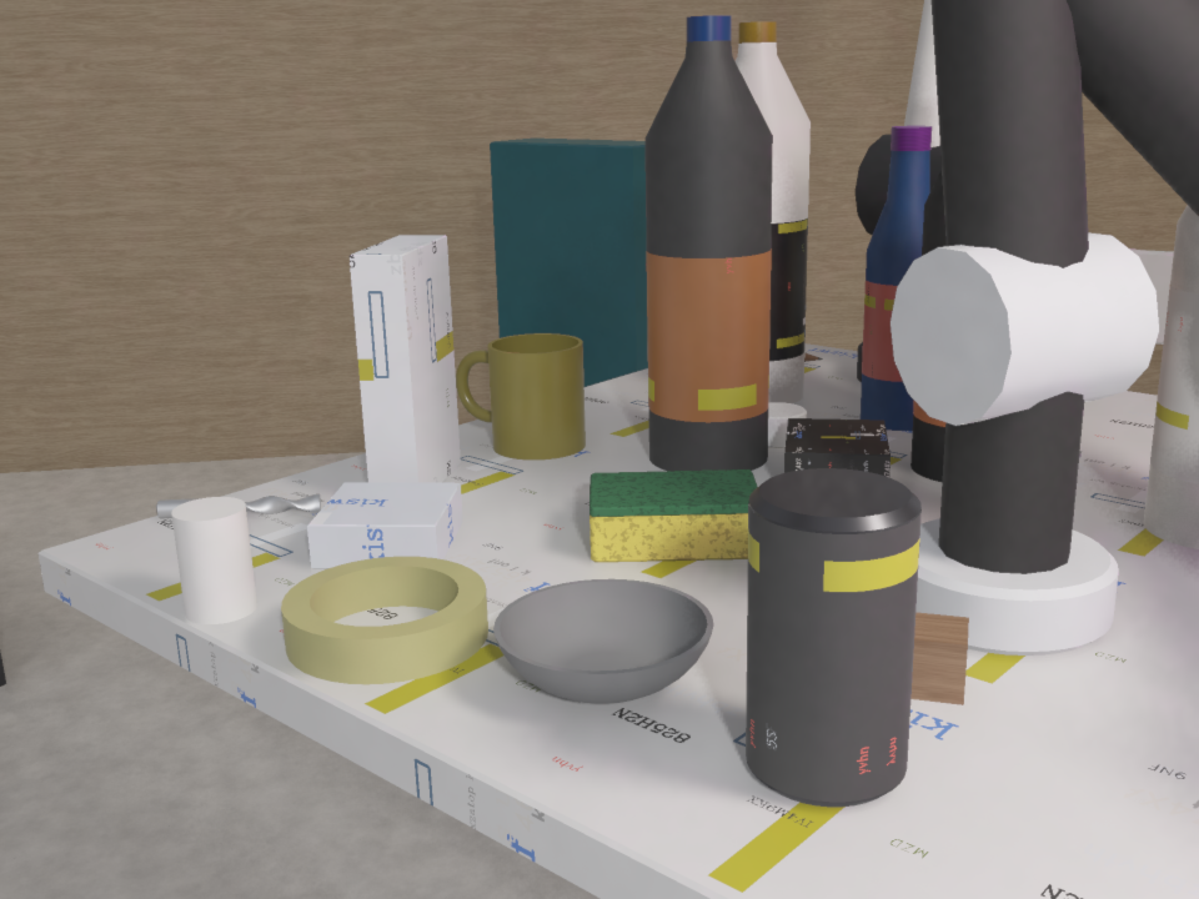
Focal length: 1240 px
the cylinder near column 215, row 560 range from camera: 65.9 cm.
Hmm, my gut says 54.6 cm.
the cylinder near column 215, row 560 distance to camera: 65.9 cm.
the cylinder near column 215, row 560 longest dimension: 6.7 cm.
